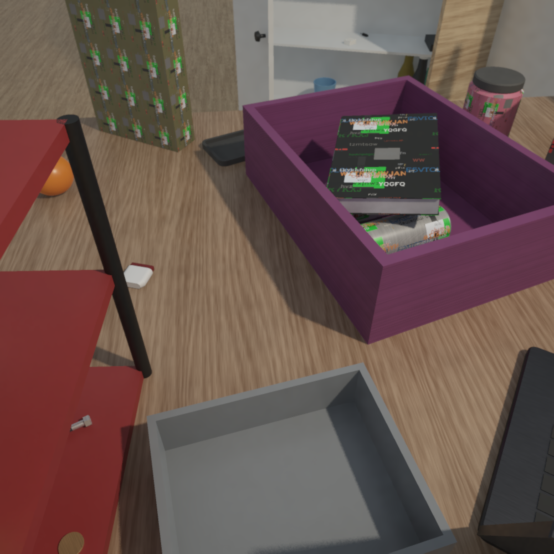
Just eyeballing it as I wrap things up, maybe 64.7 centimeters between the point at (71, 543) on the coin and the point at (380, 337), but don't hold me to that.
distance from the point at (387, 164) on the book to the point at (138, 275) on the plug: 35.6 centimeters
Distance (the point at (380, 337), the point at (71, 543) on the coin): 36.1 centimeters
